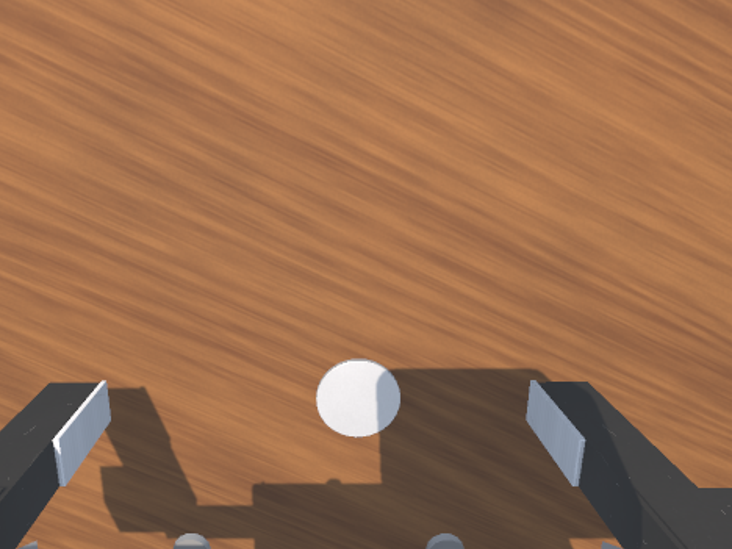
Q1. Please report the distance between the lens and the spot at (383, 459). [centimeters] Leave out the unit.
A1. 16.9

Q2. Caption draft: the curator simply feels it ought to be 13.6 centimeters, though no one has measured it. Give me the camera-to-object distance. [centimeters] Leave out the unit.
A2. 16.9

